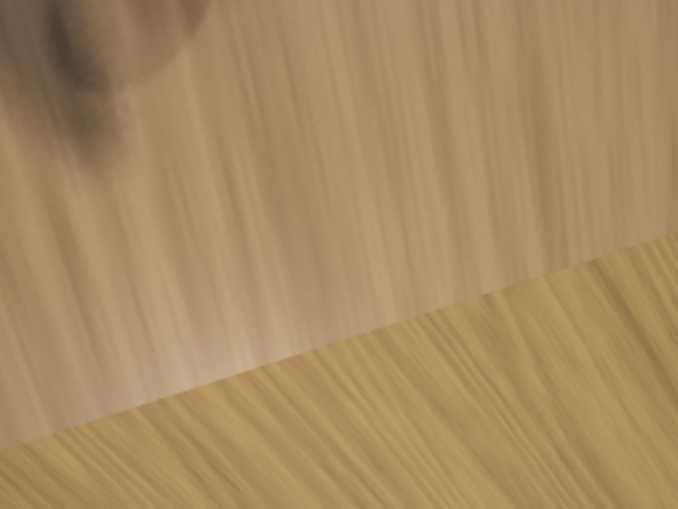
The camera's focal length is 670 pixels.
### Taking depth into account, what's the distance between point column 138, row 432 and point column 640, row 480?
18cm.

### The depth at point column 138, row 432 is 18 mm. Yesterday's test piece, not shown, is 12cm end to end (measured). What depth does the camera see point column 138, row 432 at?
About 18cm, going by the photo. Is 18 mm a typo?

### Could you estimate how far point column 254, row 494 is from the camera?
20cm.

